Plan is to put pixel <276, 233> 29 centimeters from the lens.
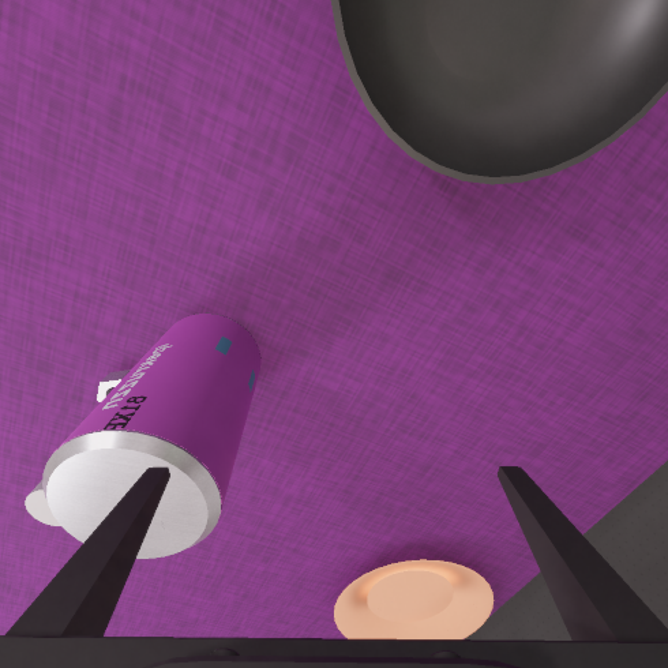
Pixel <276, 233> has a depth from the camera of 20.9 centimeters.
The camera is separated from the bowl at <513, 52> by 17.7 centimeters.
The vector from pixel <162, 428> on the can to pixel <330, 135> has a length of 16.6 centimeters.
